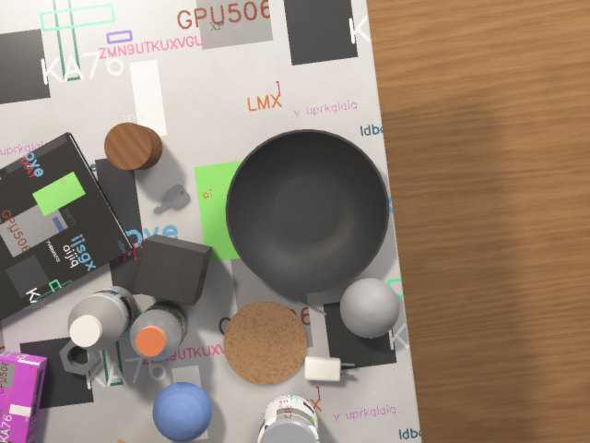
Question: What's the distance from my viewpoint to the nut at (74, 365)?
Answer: 115.8 cm

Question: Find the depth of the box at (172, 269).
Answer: 108.1 cm

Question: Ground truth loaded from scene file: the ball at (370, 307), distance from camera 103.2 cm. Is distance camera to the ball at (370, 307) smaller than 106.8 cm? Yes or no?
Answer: yes

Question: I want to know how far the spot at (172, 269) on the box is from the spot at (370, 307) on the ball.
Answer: 20.3 cm

